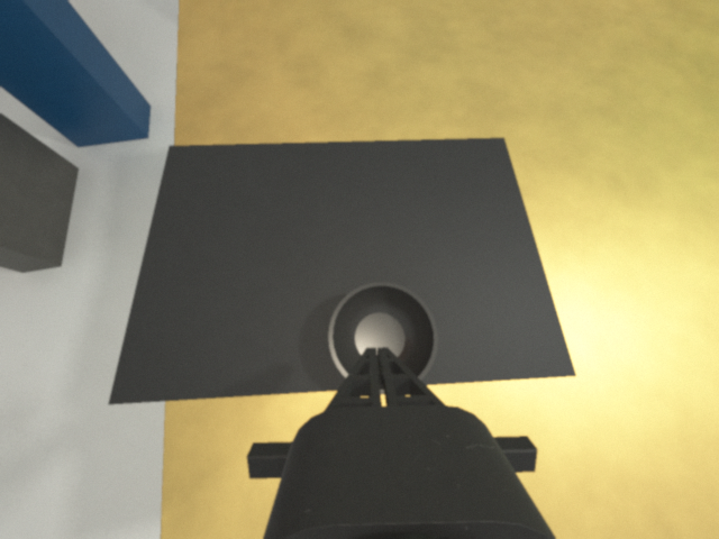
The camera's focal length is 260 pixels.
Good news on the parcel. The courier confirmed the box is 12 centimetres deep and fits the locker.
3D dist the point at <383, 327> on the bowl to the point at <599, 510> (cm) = 19.6
